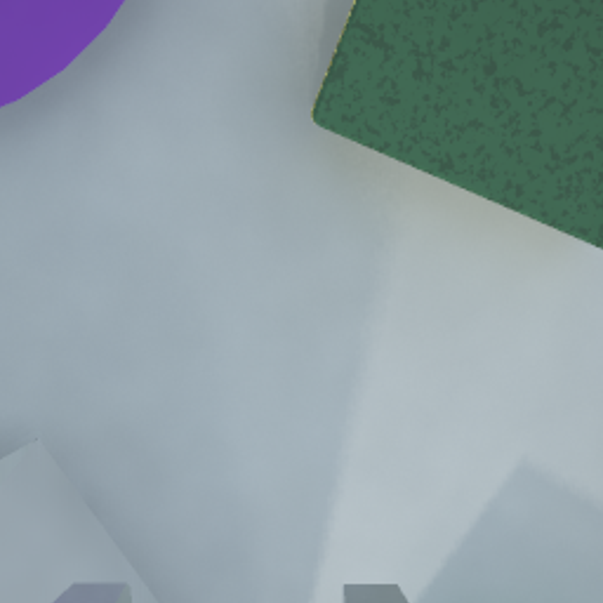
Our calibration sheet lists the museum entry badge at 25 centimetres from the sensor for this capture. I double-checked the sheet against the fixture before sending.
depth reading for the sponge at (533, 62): 19.8 centimetres.
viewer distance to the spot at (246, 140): 23.4 centimetres.
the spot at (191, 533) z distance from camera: 25.9 centimetres.
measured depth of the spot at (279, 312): 24.4 centimetres.
